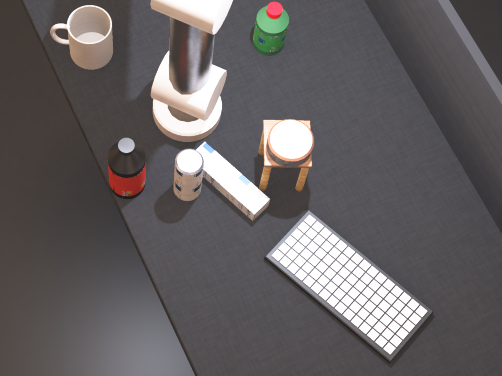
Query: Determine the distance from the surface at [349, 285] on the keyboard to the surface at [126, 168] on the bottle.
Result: around 0.47 m
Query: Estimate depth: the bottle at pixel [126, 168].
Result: around 2.24 m
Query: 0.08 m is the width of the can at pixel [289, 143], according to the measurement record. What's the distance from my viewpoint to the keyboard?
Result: around 2.19 m
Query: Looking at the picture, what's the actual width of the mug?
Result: around 0.1 m
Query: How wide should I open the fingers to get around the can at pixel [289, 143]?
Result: 0.08 m
